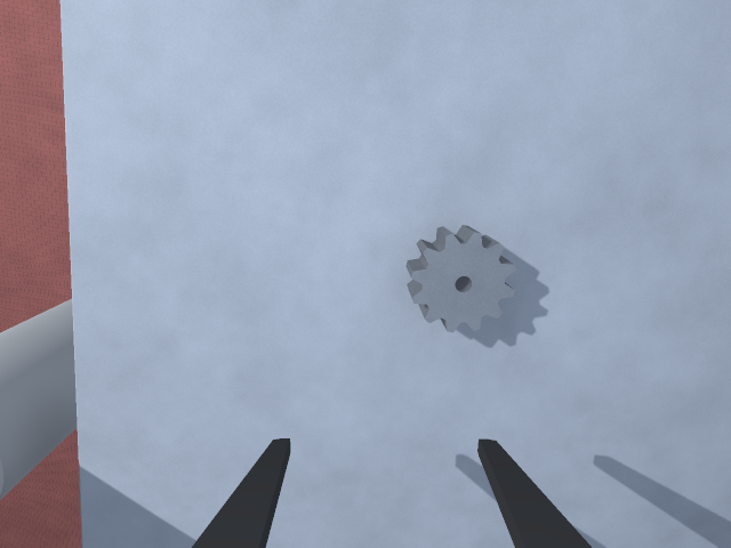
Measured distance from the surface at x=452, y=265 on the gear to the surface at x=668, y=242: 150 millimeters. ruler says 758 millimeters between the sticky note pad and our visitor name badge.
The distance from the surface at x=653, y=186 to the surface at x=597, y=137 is 50 millimeters.
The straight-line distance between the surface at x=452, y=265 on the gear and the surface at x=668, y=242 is 150 millimeters.
